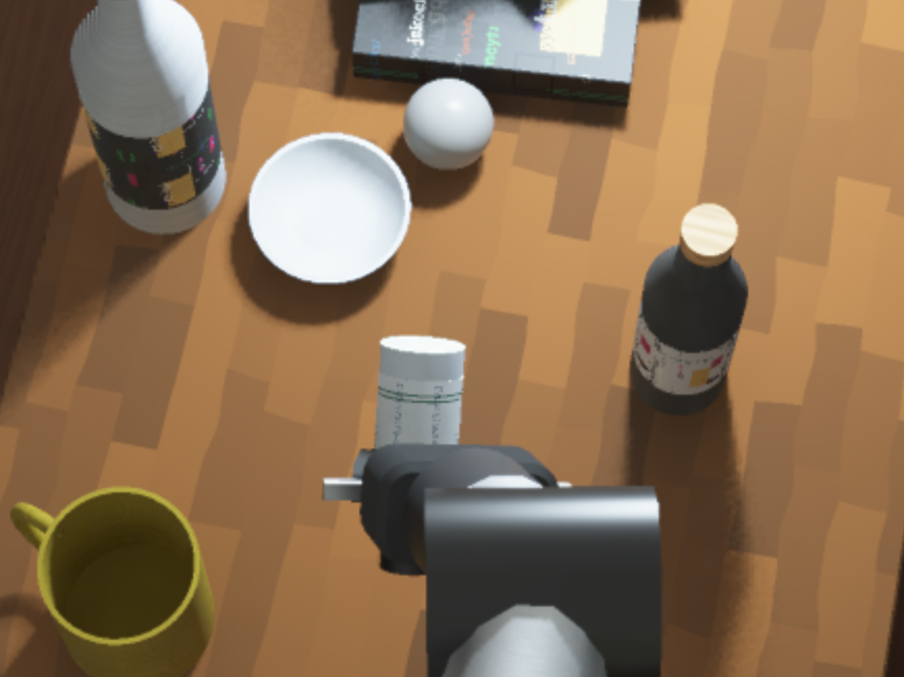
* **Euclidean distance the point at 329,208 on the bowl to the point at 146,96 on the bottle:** 22 centimetres
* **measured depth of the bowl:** 186 centimetres
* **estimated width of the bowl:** 10 centimetres
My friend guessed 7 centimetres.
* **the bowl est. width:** 10 centimetres
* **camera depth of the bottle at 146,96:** 168 centimetres
